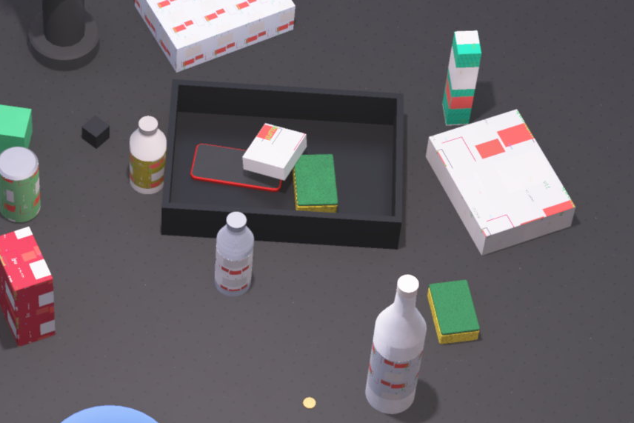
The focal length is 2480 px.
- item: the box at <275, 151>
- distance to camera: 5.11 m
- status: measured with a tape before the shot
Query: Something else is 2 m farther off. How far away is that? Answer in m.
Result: 7.11 m
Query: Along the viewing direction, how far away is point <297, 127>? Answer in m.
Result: 5.25 m
